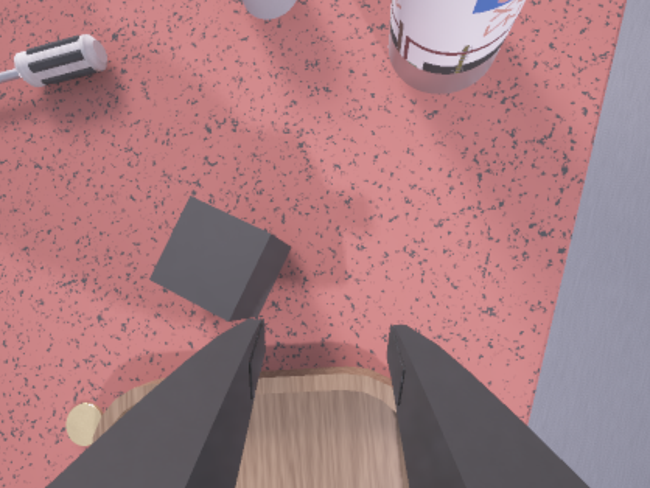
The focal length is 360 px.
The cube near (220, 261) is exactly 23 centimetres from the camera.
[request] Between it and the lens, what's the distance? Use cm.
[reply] 23 centimetres
